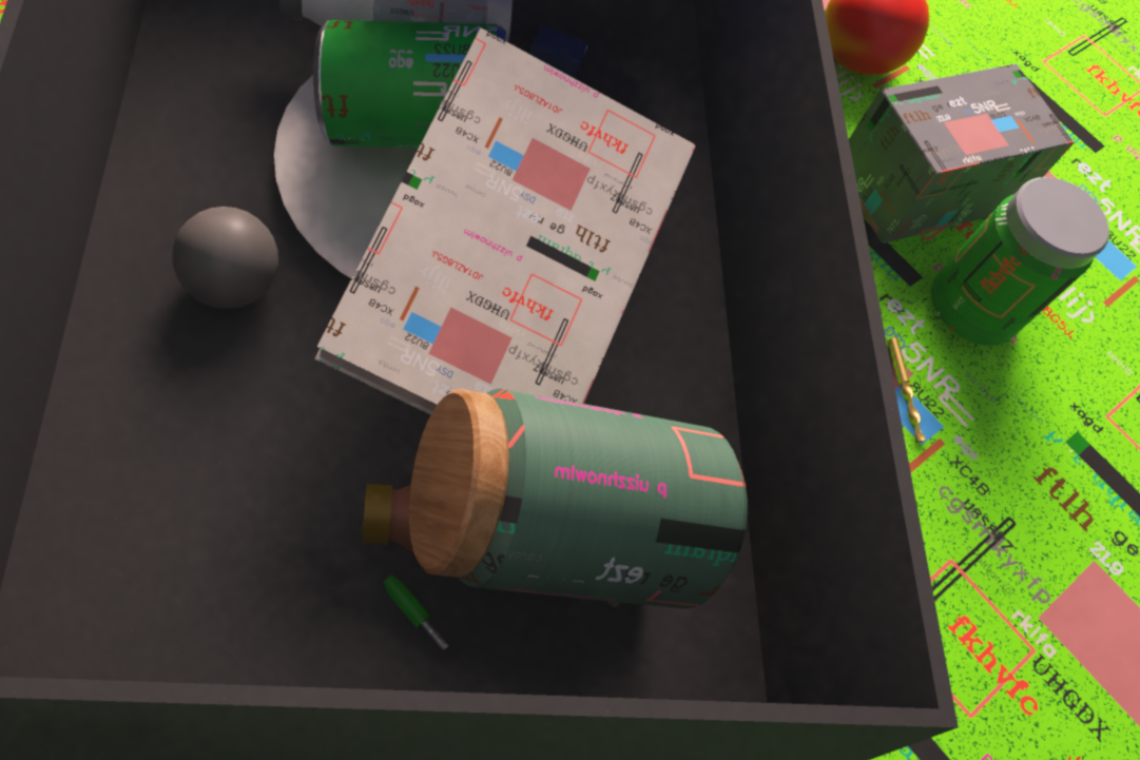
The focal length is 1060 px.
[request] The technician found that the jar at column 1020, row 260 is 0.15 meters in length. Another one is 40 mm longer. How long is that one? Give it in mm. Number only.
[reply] 190
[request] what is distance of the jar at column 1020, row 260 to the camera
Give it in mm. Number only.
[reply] 838
